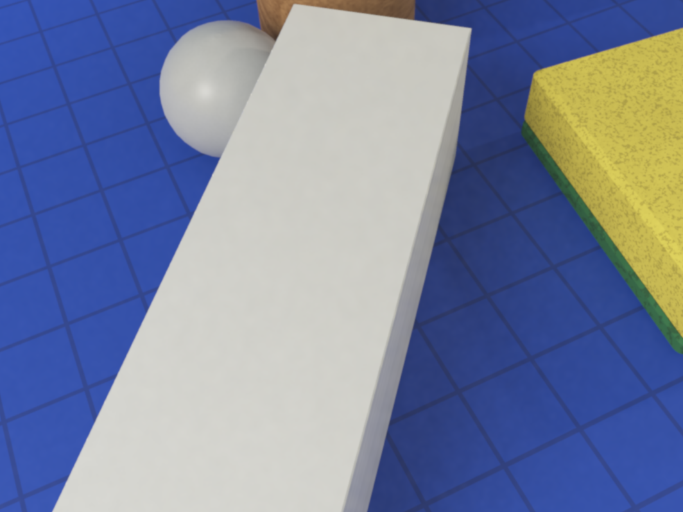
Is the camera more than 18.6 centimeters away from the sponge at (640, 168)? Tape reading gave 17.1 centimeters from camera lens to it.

No.

